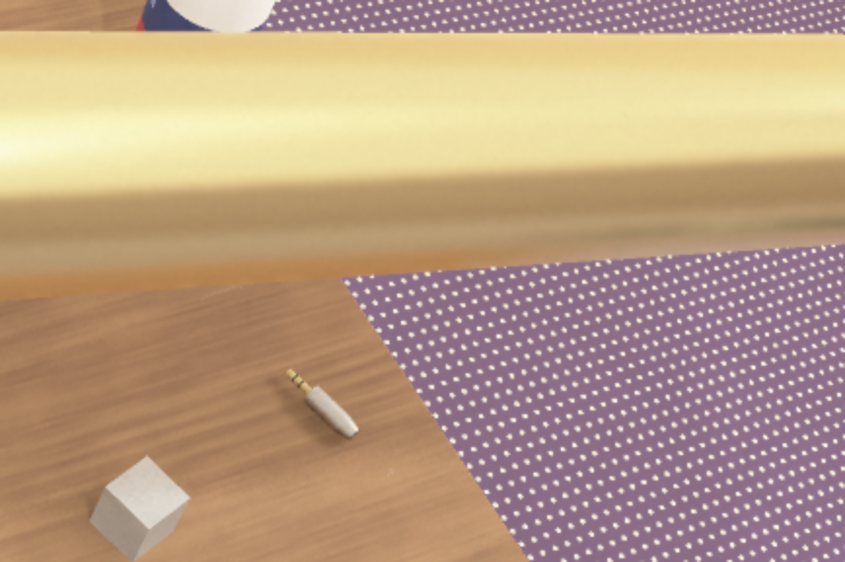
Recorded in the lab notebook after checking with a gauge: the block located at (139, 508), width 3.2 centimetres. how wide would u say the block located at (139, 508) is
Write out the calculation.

True size = 3.2 cm (given)
There's nothing to calculate: the width is 3.2 cm.
